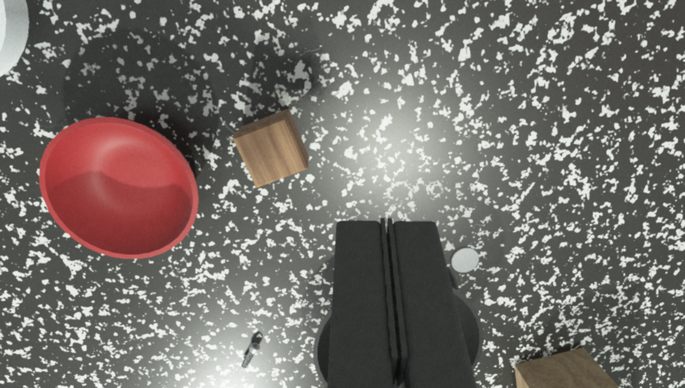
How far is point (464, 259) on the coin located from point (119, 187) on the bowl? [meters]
0.243
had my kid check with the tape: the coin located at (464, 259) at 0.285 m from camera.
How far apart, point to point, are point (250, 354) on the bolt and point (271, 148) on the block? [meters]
0.174
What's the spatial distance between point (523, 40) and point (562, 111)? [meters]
0.055
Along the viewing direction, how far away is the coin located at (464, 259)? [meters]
0.285
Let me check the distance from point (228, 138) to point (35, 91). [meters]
0.112
